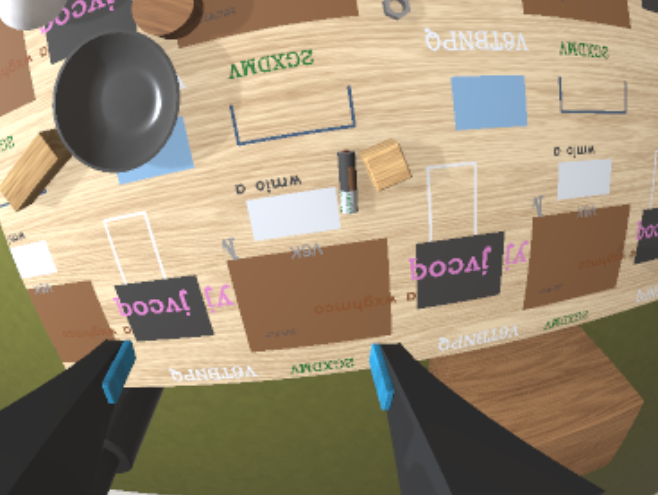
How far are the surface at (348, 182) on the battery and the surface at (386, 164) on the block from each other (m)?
Around 0.035 m, point to point.
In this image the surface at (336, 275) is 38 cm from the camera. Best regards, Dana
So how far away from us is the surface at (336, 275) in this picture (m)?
That's 0.38 m.
